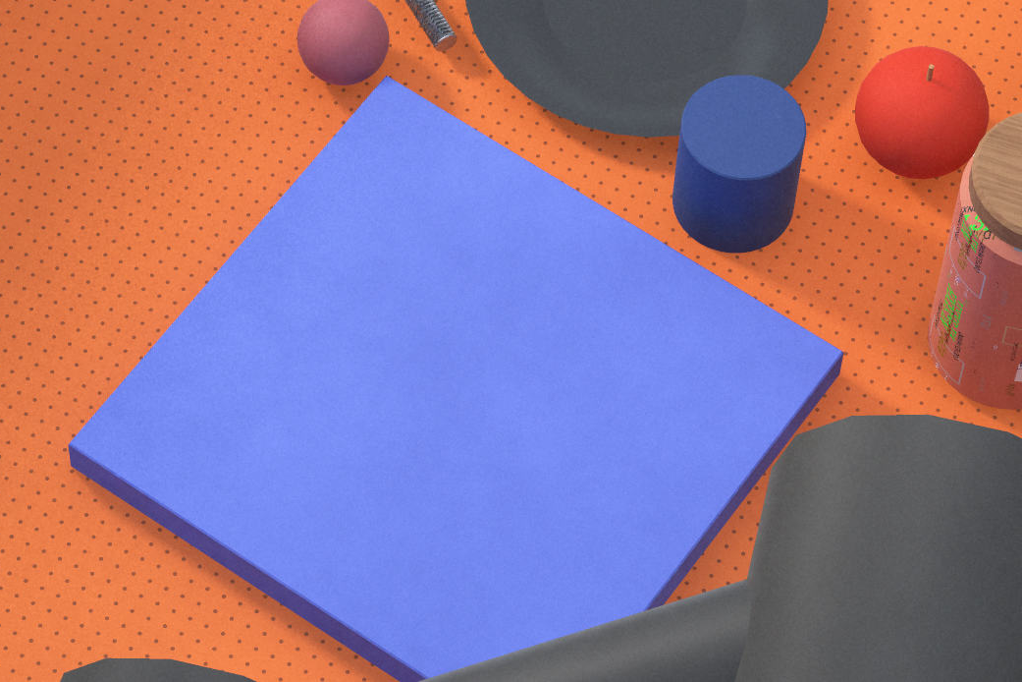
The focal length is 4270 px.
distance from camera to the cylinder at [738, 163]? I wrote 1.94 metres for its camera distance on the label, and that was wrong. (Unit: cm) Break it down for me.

Actual span ≈ 5.5 cm
Edges: (677, 156), (799, 171)
Span in pixels = √((799 - 677)² + (171 - 156)²) = 123 px
Distance from the camera = focal length · actual span / span in pixels = 4270 · 5.5 / 123 = 190.9 cm
